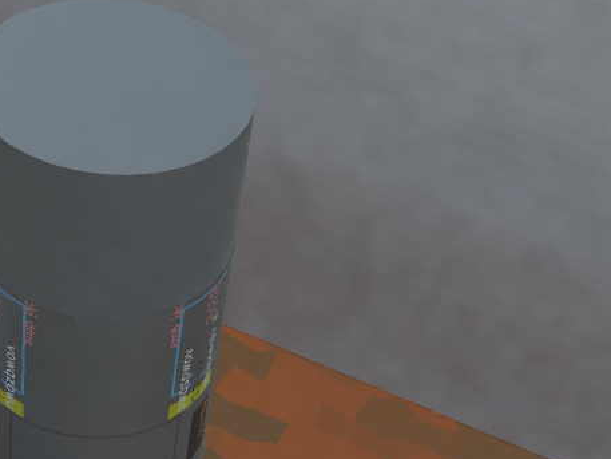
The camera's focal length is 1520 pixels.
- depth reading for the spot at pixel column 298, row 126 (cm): 82.1
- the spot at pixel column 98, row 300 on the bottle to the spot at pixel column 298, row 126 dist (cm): 51.4
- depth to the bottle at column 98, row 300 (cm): 31.4
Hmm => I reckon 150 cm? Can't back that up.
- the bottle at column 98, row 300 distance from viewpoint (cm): 31.4
